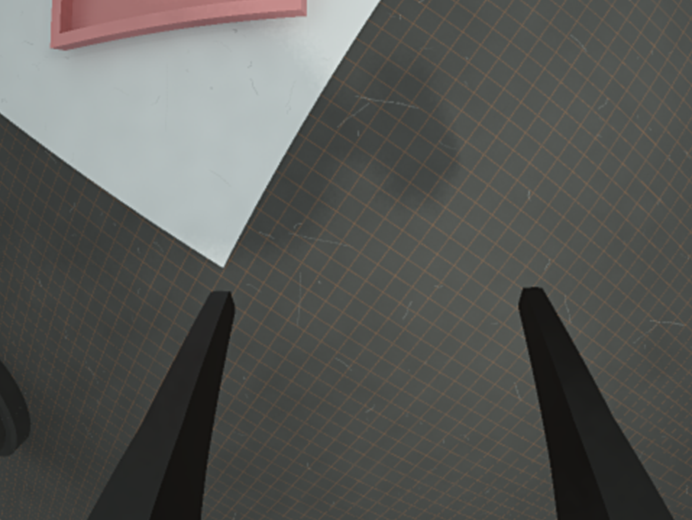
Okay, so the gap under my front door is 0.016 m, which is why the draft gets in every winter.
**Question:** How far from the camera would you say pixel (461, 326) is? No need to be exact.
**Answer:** 0.2 m

